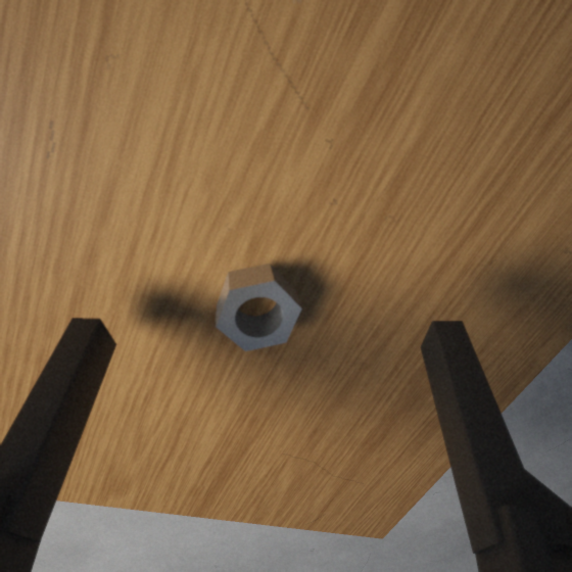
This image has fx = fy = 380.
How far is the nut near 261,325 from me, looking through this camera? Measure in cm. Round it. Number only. 14
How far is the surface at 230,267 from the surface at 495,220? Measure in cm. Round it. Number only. 10
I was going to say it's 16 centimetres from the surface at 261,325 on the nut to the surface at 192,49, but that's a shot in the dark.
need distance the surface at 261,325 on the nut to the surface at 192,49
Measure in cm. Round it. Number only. 9
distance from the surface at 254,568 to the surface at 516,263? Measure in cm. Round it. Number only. 23
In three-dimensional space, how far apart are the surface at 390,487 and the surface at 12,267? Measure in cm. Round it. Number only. 21
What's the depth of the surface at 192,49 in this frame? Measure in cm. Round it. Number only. 10
